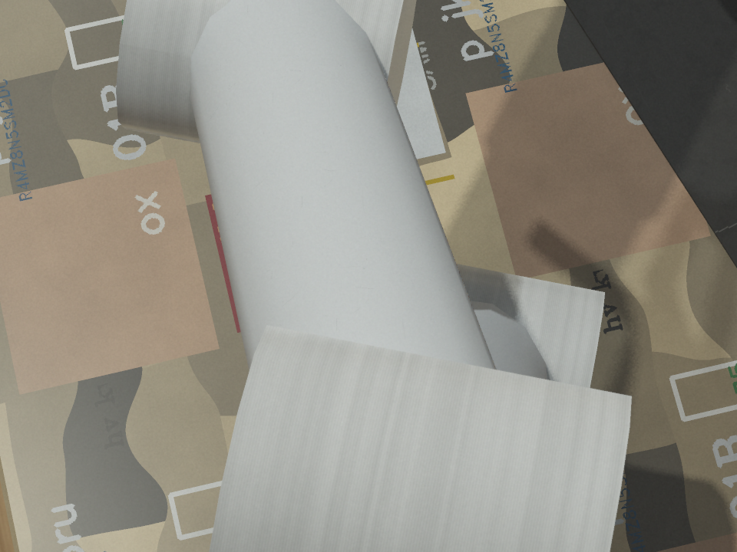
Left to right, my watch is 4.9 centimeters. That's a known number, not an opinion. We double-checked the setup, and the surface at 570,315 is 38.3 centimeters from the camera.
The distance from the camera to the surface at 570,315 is 38.3 centimeters.
